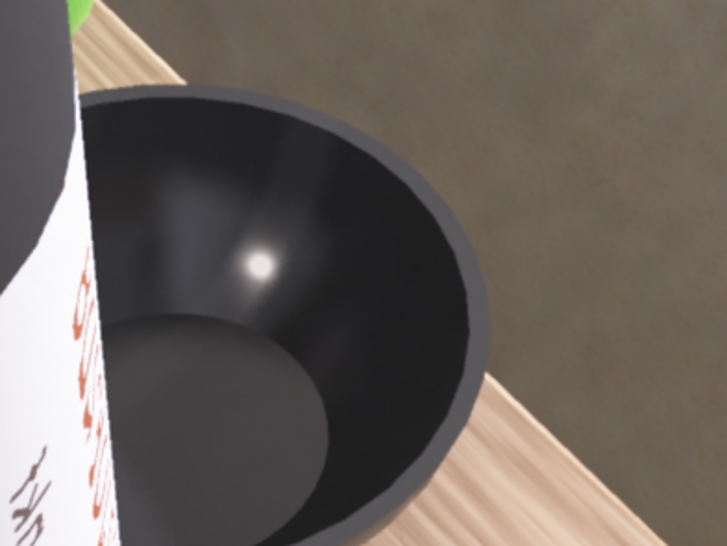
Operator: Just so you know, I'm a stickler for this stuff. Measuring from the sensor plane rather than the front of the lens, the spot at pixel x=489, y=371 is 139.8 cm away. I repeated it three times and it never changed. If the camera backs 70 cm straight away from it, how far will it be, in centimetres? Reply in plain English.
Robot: That would be 209.8 cm.
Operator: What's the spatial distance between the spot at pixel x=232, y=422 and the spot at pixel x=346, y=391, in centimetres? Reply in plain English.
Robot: 2.5 cm
